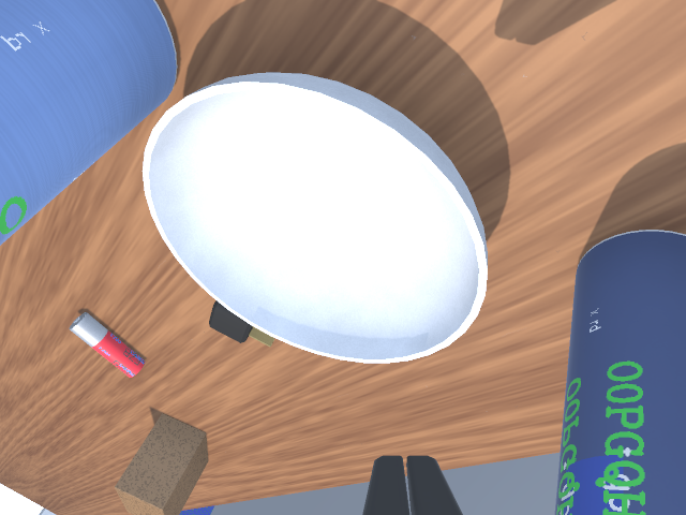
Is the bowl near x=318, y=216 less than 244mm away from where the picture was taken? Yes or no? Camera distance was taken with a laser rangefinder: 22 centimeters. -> yes
